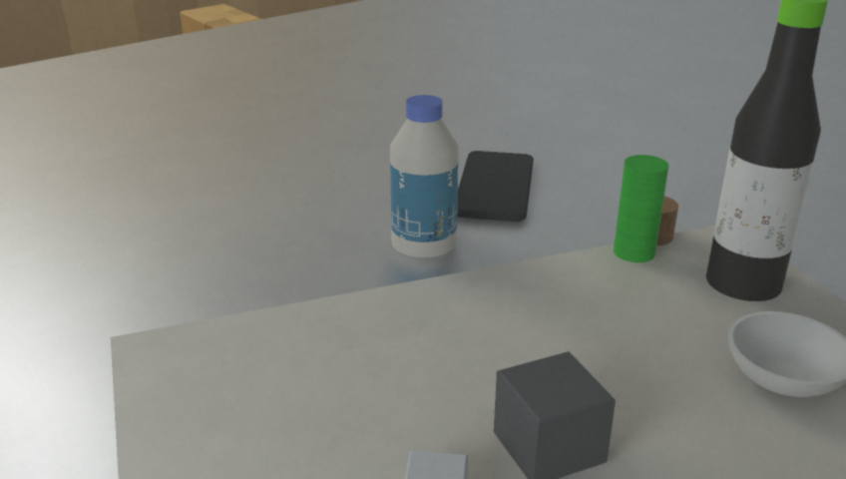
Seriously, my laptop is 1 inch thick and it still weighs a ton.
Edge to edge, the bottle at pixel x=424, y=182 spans 2.2 inches.
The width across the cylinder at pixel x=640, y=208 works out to 1.4 inches.
